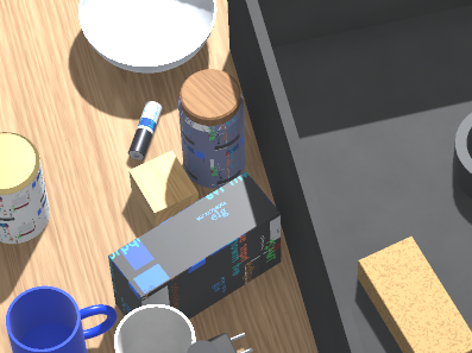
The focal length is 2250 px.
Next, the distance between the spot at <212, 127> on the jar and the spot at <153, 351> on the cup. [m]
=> 0.23 meters.
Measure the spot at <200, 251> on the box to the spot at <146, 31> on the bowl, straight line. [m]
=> 0.35 meters.
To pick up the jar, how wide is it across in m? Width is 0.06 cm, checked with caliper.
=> It looks closer to 0.06 meters, so I'd double-check that 0.06 cm.
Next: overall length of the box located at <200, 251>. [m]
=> 0.19 meters.
